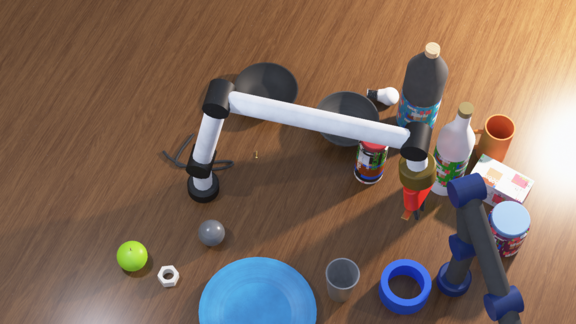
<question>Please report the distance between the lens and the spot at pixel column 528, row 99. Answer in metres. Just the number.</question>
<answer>2.55</answer>
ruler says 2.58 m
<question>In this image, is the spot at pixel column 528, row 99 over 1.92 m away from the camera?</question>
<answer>yes</answer>
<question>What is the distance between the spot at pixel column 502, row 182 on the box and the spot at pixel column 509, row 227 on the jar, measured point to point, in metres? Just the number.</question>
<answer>0.13</answer>
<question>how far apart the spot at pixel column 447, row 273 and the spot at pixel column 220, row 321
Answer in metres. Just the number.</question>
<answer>0.49</answer>
